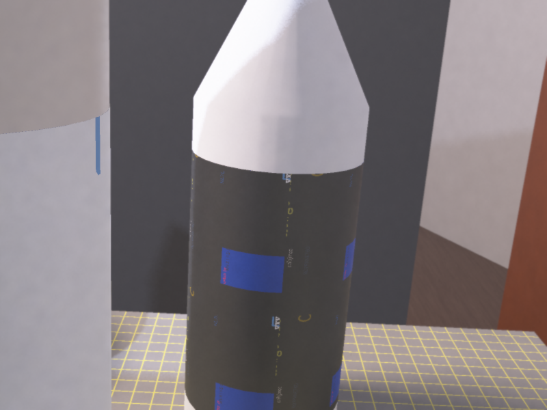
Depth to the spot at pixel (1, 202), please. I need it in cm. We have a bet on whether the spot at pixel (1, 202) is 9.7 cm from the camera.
12

